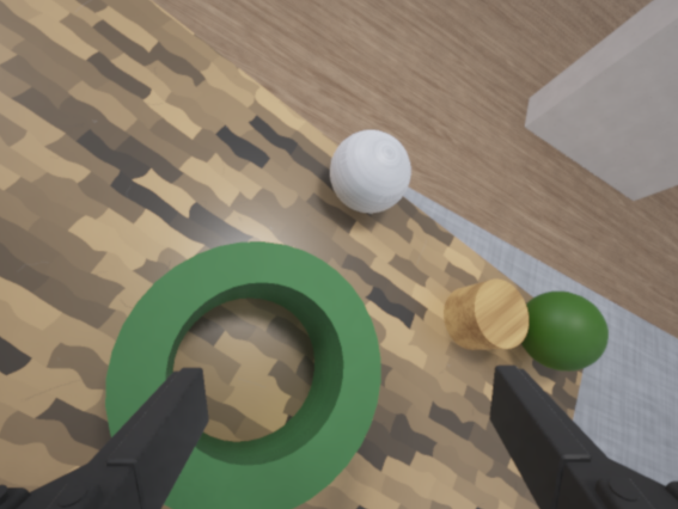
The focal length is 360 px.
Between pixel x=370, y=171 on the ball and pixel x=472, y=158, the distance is 58.3 inches.
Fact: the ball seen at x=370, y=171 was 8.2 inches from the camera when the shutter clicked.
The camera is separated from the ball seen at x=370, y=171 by 8.2 inches.
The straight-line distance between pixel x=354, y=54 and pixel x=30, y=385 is 61.5 inches.
